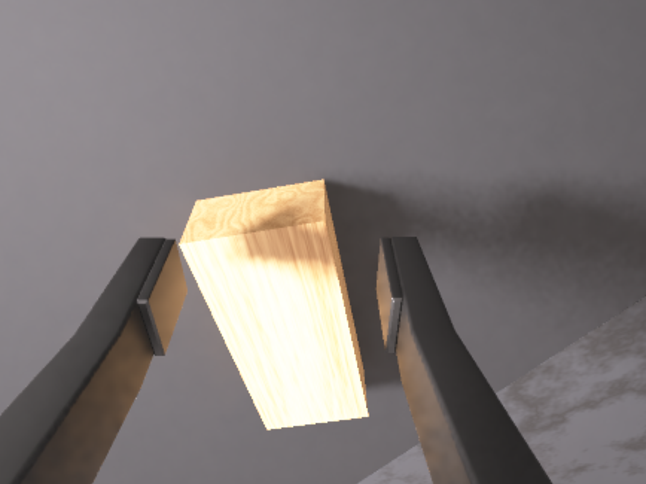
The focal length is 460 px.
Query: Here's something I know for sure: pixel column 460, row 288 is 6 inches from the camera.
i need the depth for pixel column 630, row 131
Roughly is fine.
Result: 5 inches
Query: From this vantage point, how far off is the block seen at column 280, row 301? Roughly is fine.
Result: 5 inches
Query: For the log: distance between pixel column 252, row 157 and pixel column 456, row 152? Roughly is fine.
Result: 2 inches
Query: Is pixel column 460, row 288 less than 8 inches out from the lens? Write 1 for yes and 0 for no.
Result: 1
